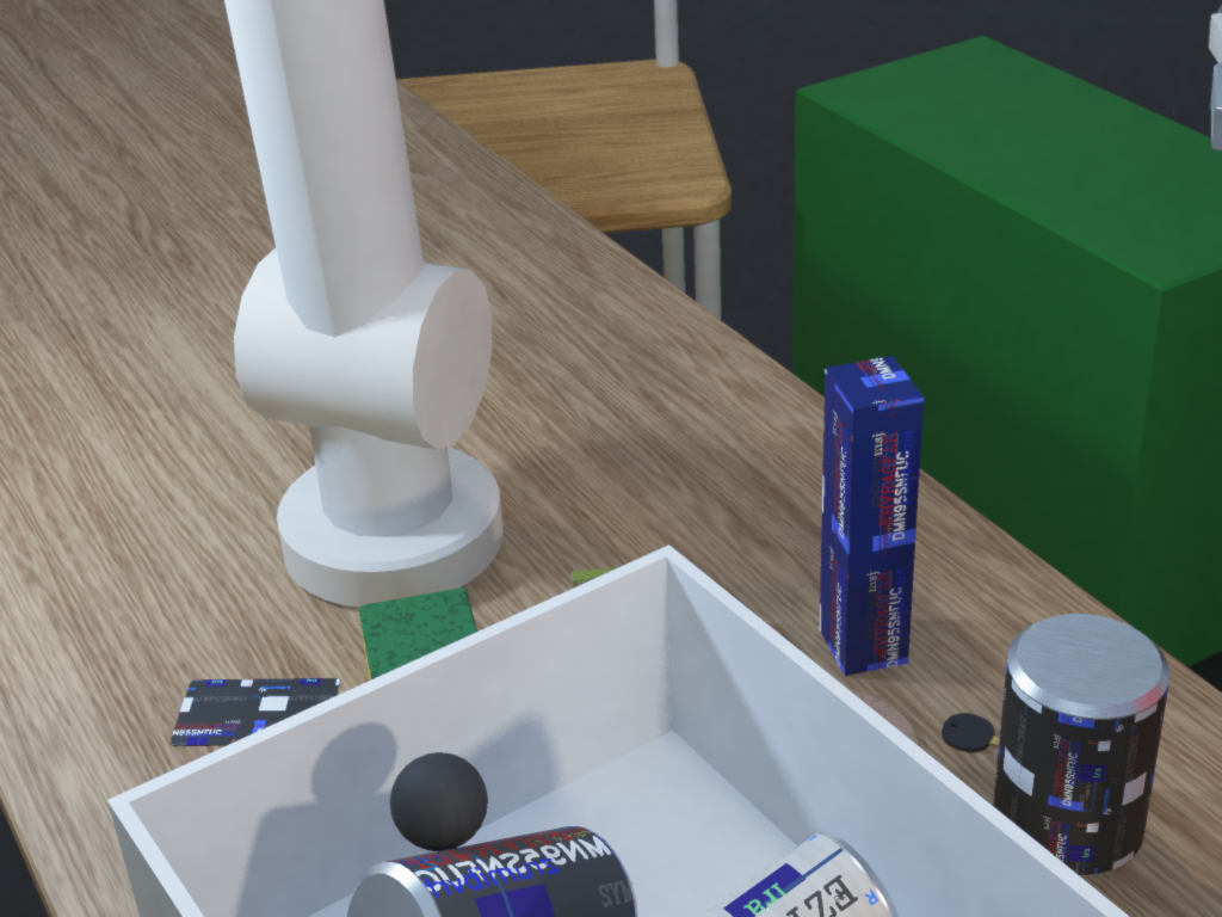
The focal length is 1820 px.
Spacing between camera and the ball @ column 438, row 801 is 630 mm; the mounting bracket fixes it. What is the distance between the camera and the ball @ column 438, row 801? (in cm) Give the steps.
Depth ≈ 63.0 cm, as given
There's nothing to calculate: the depth is 63.0 cm.
